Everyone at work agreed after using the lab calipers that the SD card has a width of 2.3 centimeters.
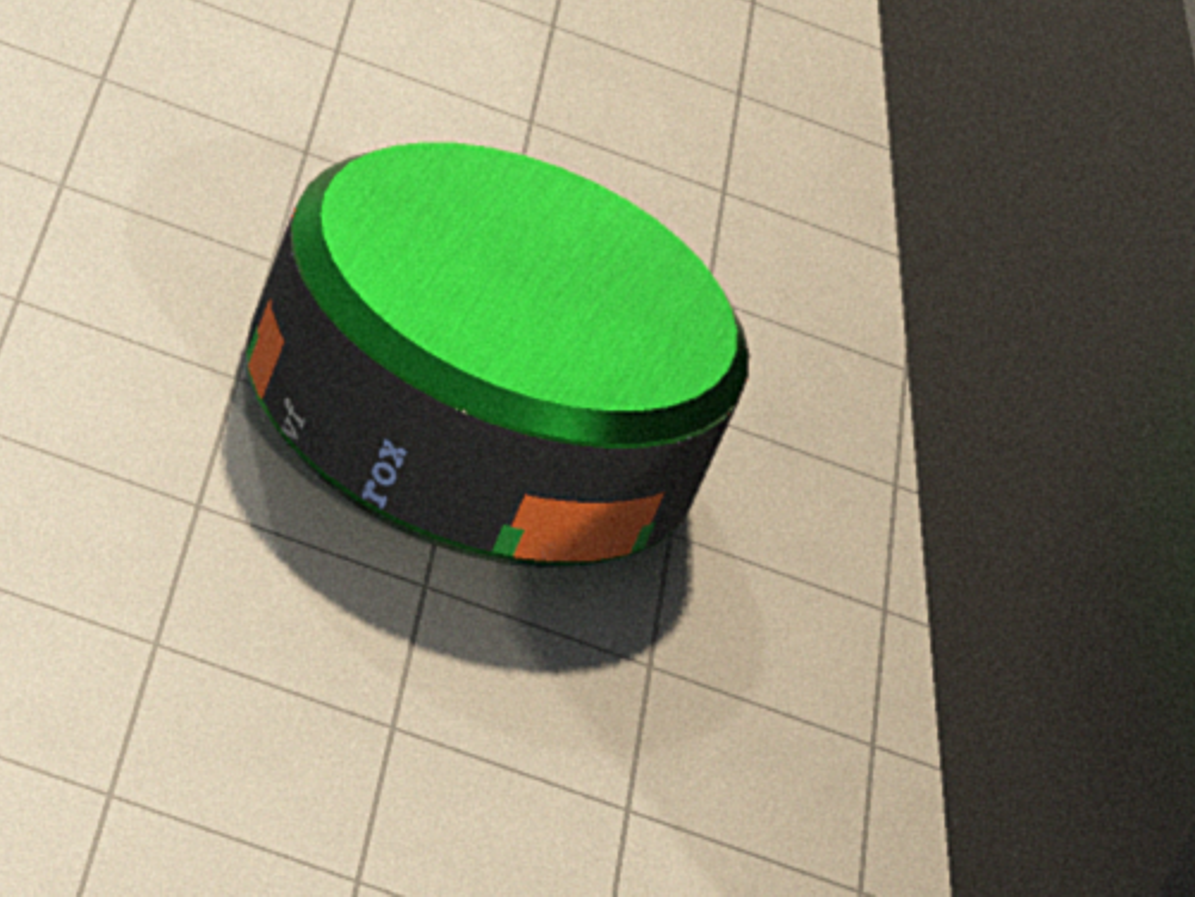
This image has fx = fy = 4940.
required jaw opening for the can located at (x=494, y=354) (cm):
8.4
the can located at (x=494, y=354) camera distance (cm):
83.8
